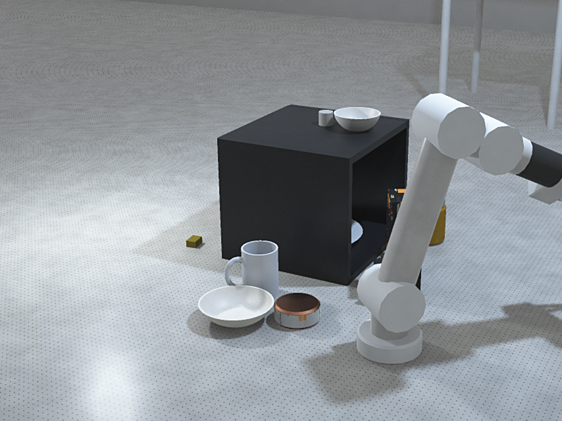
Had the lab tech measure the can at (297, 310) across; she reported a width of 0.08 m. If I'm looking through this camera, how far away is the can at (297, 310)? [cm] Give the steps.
True span ≈ 8.0 cm (your figure)
Edge pixels: (274, 311), (320, 311)
Span in pixels = 320 - 274 = 46 px
Focal length ≈ 850 px
Depth = focal length × true span / span in pixels = 850 × 8.0 / 46 = 147.8 cm
